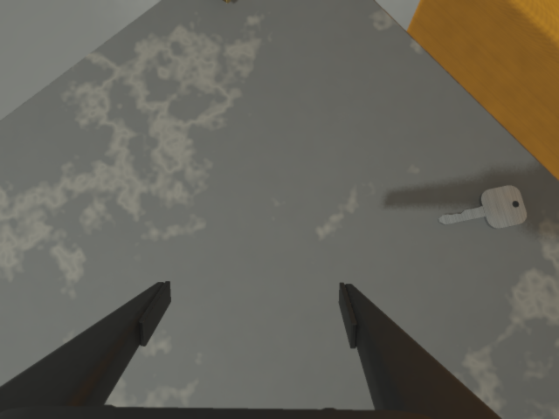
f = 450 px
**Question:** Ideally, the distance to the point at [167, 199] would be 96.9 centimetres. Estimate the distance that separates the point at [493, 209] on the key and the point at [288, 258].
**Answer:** ~12.2 centimetres

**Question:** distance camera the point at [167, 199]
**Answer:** ~26.9 centimetres

